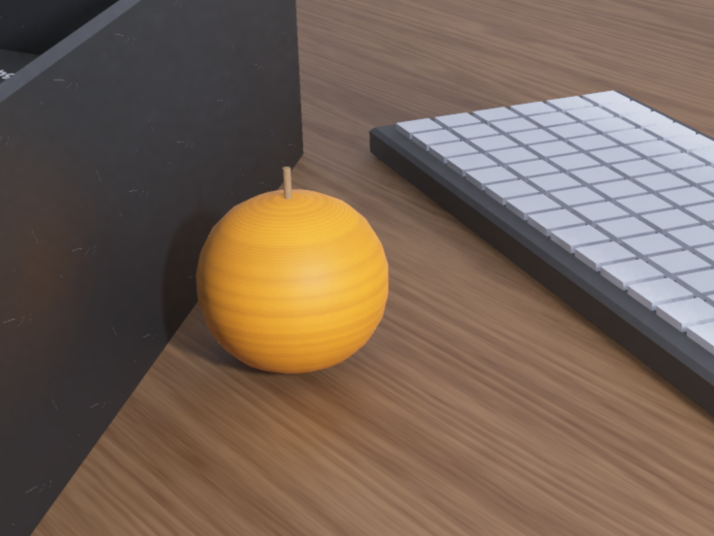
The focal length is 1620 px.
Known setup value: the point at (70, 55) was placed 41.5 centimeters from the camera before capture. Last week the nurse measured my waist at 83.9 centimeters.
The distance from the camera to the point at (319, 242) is 45.5 centimeters.
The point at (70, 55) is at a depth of 41.5 centimeters.
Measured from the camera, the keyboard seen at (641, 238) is 53.1 centimeters away.
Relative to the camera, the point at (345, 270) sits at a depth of 45.6 centimeters.
